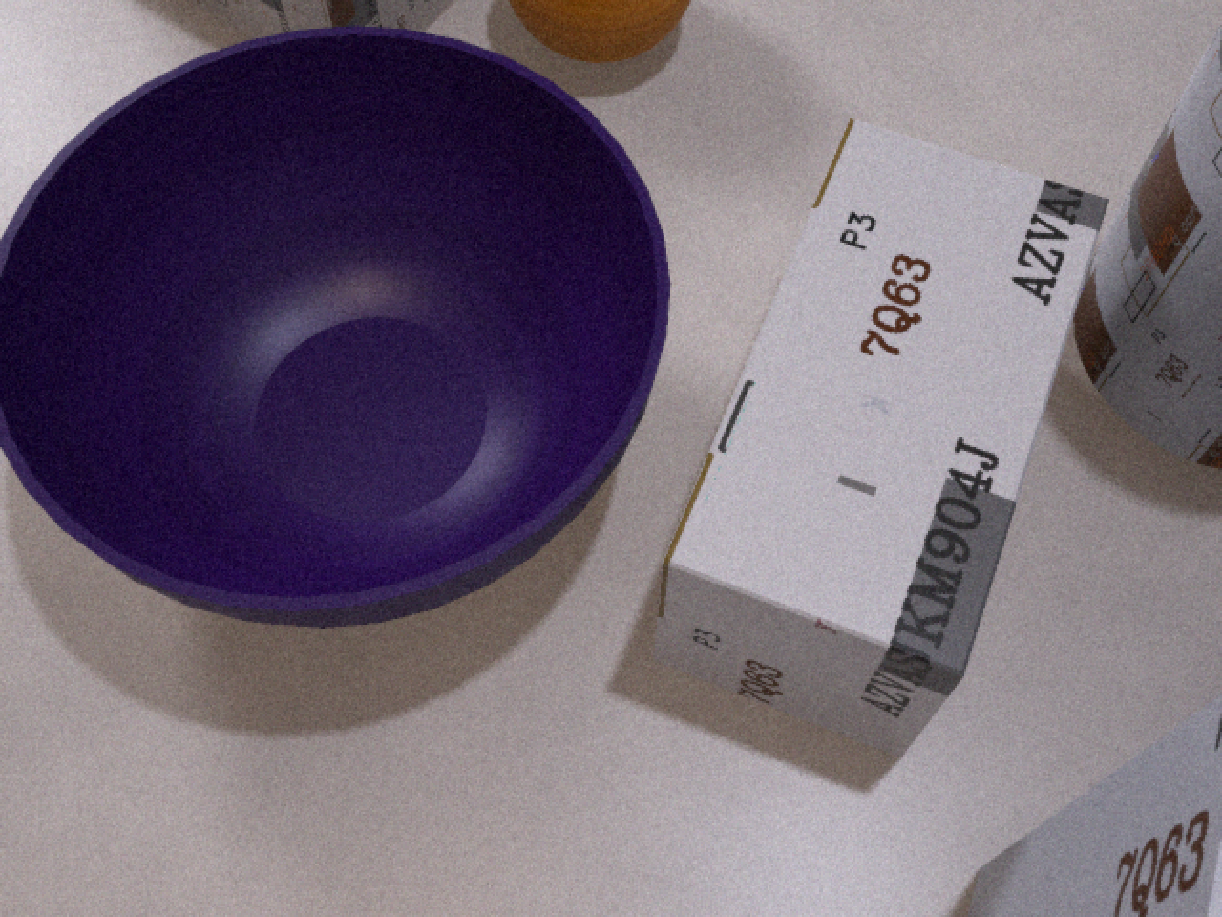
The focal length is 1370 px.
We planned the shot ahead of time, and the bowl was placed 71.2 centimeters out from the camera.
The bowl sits 71.2 centimeters from the camera.
